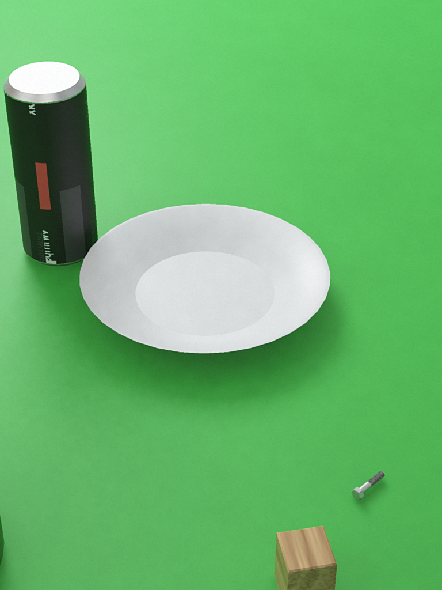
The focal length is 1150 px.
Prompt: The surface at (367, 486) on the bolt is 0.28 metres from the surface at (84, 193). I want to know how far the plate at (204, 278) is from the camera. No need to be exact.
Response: Around 0.78 metres.

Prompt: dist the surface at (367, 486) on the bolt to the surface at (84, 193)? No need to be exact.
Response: 0.28 metres.

